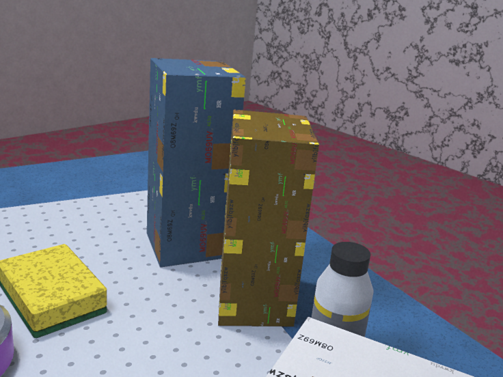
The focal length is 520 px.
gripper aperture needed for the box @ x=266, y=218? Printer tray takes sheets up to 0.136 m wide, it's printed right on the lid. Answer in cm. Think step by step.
Distance ≈ 42.2 cm
Endpoints: (225, 217), (308, 223)
Apparent size = sqrt((308 - 225)^2 + (223 - 217)^2) = 83 px
Actual size = distance * apparent size / focal length = 42.2 * 83 / 520 = 6.7 cm
